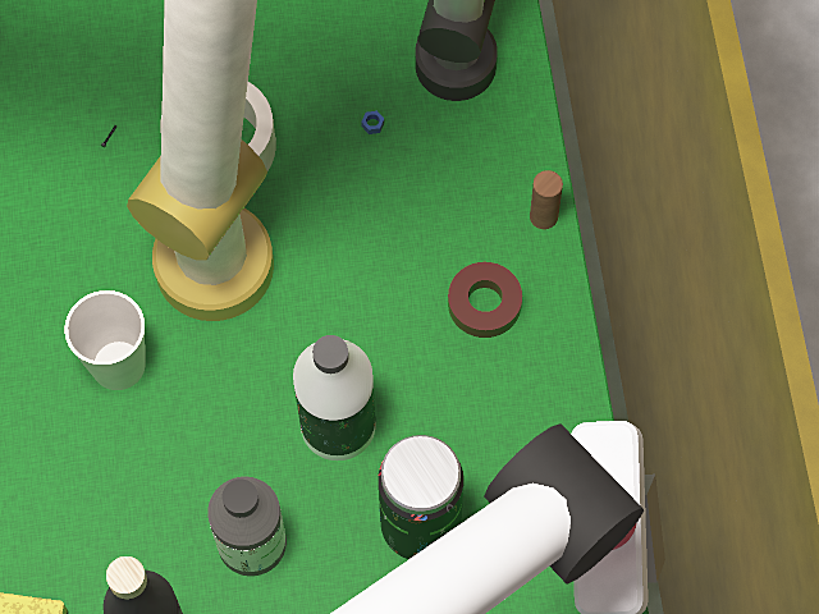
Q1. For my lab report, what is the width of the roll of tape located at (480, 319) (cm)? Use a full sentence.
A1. The true width of the roll of tape located at (480, 319) is 7 cm.

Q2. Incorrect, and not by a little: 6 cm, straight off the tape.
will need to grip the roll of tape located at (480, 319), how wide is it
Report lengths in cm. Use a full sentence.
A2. Edge to edge, the roll of tape located at (480, 319) spans 6 cm.

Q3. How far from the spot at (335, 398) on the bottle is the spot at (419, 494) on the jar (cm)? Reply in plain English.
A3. Straight-line distance, the spot at (419, 494) on the jar to the spot at (335, 398) on the bottle: 10 cm.

